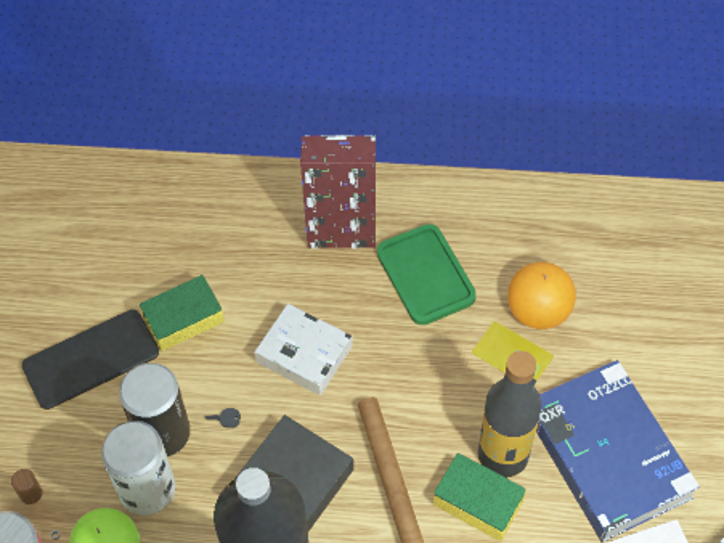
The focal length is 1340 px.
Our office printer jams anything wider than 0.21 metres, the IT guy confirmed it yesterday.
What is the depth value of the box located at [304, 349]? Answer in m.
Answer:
1.6
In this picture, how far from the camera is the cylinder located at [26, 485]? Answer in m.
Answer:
1.5
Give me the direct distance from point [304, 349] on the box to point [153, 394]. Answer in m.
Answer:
0.21
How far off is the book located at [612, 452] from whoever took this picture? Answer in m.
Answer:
1.52
